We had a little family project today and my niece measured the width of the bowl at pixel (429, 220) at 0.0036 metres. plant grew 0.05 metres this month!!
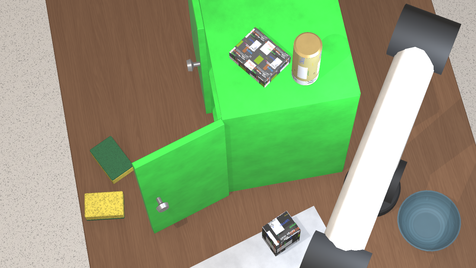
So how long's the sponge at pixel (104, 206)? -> 0.09 metres
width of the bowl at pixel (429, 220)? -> I think there's been a mix-up: it looks like 0.14 metres, not 0.0036 metres.
